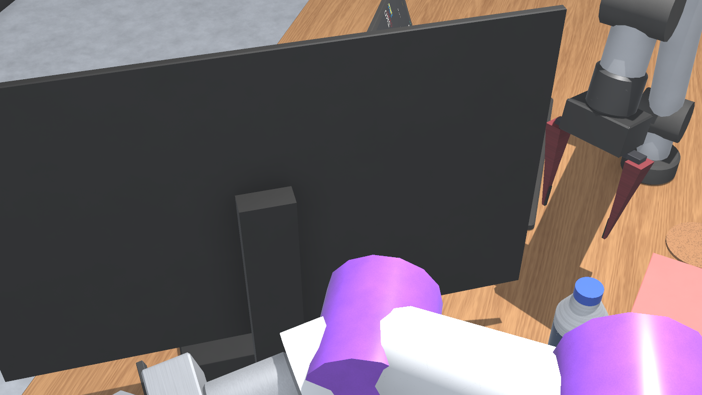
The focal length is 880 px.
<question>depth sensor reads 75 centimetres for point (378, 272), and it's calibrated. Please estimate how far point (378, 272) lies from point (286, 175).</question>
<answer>17.4 centimetres</answer>
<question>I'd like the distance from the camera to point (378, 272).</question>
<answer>75 centimetres</answer>
